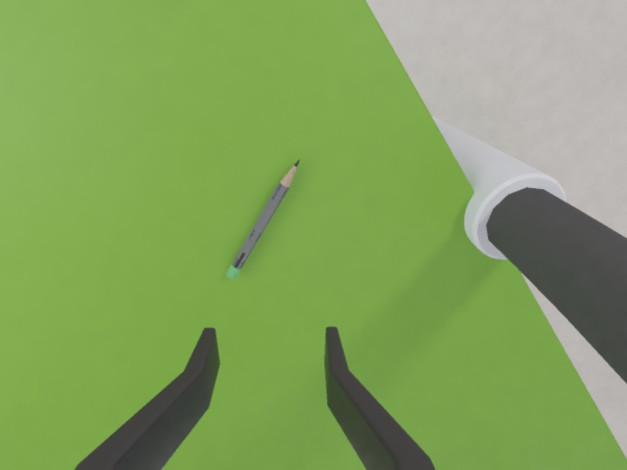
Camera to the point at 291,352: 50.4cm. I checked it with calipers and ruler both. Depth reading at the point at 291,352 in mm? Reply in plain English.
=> Seen from the camera, the point at 291,352 lies at a depth of 504 millimetres.
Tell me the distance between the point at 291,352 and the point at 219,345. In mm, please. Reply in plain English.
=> Between the point at 291,352 and the point at 219,345, the distance is 96 millimetres.
